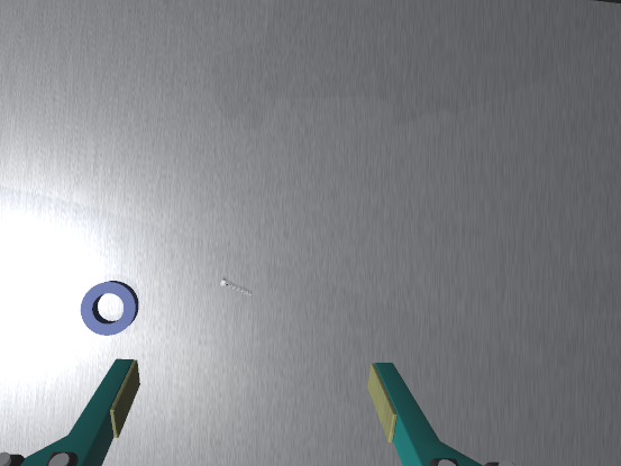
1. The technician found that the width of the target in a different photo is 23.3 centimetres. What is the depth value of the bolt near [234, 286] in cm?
41.5 centimetres
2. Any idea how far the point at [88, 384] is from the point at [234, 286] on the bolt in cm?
18.8 centimetres
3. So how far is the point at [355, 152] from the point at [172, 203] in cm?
22.5 centimetres
